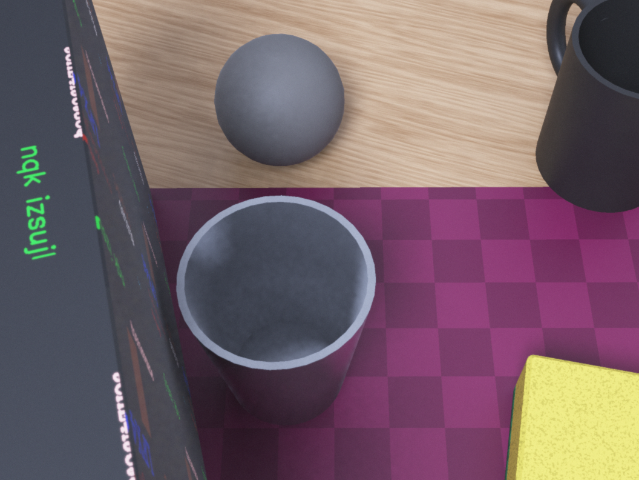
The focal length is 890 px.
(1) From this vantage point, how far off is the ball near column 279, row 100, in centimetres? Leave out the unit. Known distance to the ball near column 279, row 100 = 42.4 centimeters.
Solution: 42.4
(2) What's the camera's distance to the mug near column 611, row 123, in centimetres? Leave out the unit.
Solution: 40.2
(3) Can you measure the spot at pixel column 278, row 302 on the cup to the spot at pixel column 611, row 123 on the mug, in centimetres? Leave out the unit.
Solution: 17.2
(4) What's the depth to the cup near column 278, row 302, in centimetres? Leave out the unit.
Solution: 40.9
